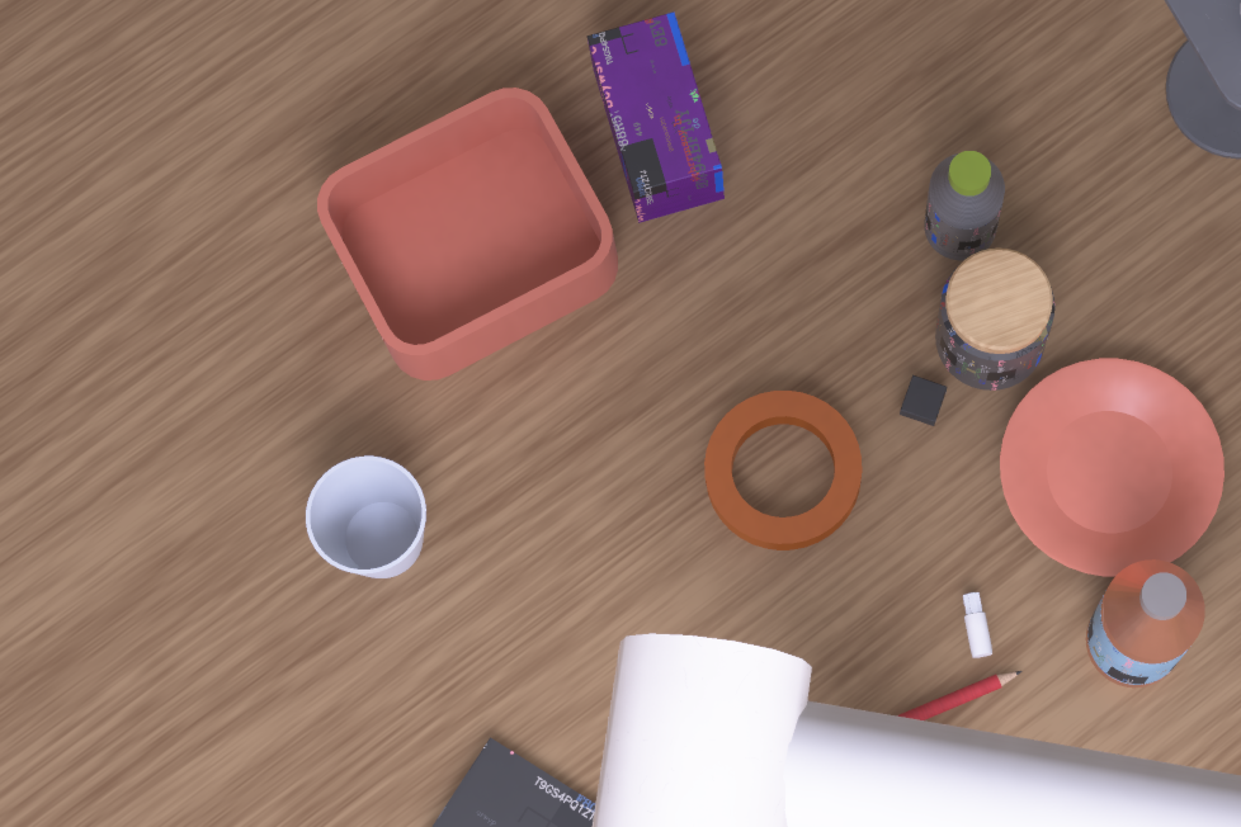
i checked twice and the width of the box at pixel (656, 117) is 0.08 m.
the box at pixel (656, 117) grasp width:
0.08 m
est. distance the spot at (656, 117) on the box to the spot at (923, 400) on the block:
0.34 m
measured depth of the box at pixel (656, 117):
2.46 m
